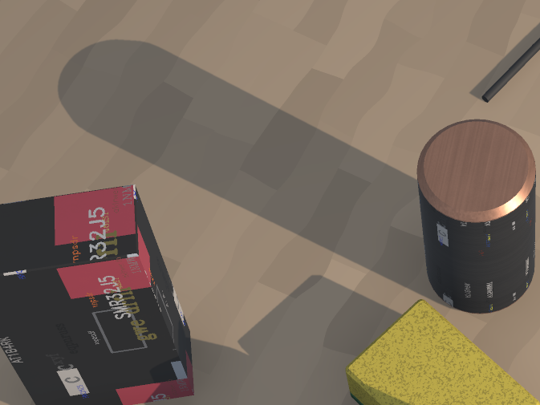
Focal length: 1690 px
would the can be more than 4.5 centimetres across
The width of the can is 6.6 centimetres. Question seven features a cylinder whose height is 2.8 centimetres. Yes.
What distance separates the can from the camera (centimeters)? 95.6
